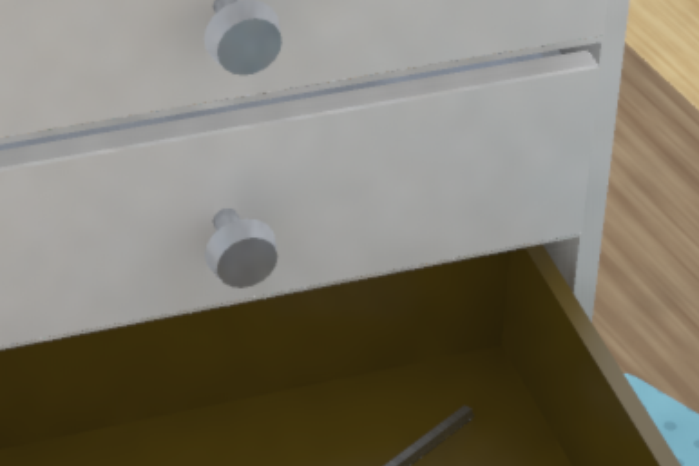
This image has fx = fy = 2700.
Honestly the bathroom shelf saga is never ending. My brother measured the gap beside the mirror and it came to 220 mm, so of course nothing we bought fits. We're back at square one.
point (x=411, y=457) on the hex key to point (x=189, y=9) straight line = 250 mm
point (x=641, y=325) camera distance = 1236 mm
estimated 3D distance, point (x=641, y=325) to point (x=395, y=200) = 215 mm
